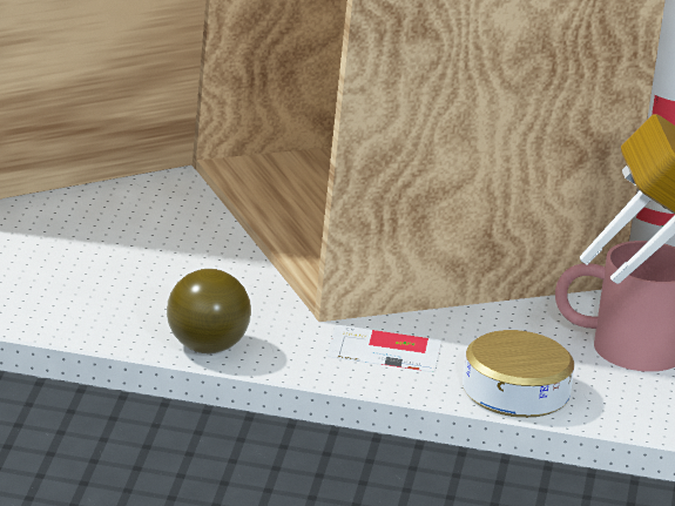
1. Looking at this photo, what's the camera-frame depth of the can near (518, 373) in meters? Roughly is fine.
about 2.6 m
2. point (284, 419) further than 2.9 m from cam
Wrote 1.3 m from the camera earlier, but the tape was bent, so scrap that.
yes
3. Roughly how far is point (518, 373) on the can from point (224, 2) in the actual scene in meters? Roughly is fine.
about 0.5 m
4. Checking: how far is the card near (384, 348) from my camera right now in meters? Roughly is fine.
about 2.7 m
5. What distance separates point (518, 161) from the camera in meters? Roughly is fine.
about 2.8 m
